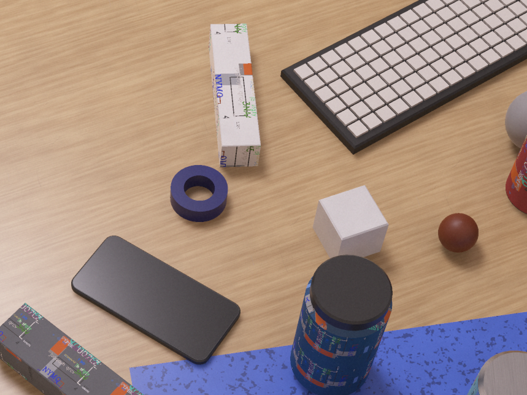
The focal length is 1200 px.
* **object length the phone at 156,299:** 6.2 in
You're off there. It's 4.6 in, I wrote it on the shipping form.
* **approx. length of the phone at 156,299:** 4.6 in
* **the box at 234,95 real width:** 1.3 in
